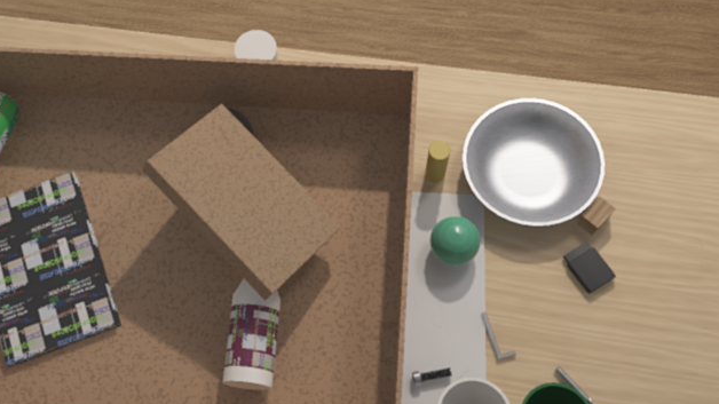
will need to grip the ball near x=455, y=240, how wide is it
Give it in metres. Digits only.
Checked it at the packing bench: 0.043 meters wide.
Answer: 0.043
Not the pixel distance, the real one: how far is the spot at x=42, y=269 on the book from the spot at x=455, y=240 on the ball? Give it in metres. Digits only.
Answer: 0.38
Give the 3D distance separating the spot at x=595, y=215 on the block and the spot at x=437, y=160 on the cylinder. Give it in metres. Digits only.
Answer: 0.147
